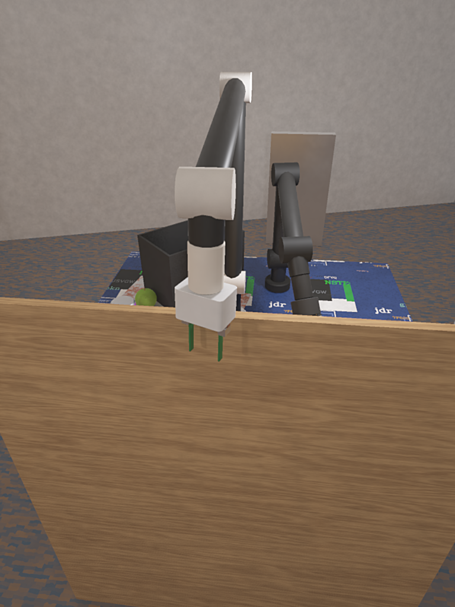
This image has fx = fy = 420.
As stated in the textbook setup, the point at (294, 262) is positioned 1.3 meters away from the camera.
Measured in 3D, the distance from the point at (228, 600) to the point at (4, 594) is 0.941 meters.
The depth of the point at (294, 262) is 1.3 meters.
